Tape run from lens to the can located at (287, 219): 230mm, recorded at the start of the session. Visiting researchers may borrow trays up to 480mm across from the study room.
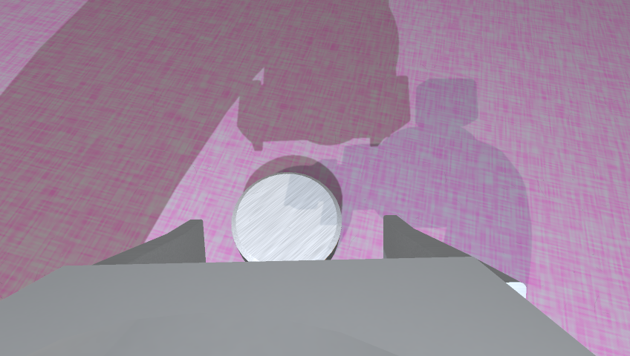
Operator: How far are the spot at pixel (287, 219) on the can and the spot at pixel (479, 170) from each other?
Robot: 171mm
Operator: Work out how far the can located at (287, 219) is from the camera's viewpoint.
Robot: The answer is 230mm.
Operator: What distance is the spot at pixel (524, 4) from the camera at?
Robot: The camera is 406mm from the spot at pixel (524, 4).
